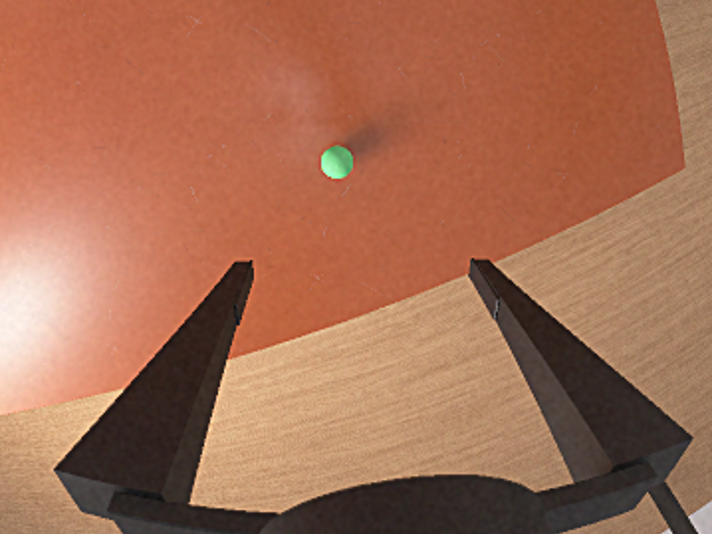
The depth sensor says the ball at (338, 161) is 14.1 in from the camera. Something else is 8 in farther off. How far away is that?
That would be 22.1 in.
